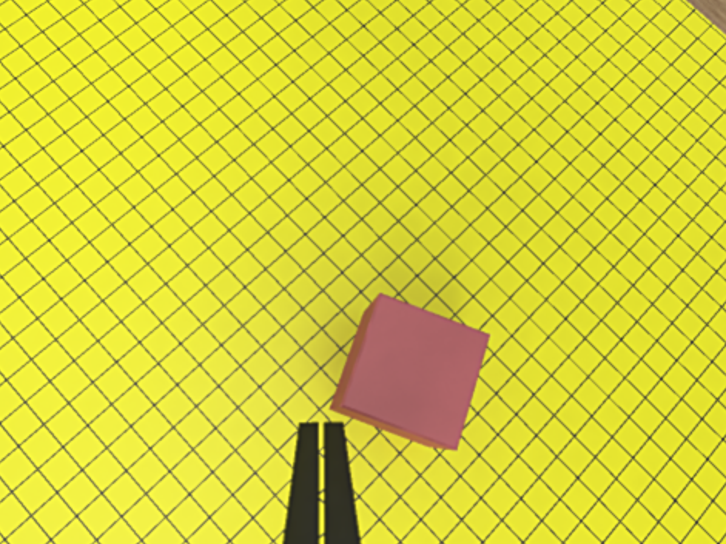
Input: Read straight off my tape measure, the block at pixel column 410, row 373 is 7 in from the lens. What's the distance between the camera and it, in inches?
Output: 7
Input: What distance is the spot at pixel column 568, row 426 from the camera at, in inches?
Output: 9
